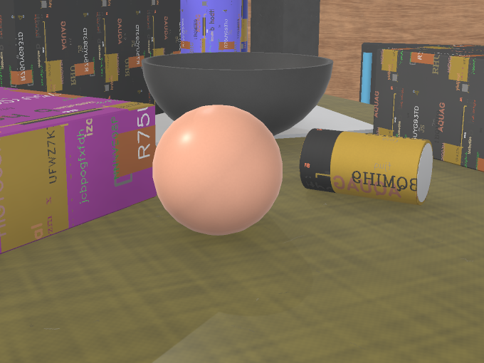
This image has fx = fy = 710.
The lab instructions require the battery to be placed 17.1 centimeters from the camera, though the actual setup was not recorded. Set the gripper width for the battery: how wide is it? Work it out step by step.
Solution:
Distance from the camera ≈ 35.9 cm
Edge pixels: (362, 196), (369, 133)
Size in pixels = sqrt((369 - 362)^2 + (196 - 133)^2) = 63 px
True size = distance from the camera * size in pixels / focal length = 35.9 * 63 / 710 = 3.2 cm
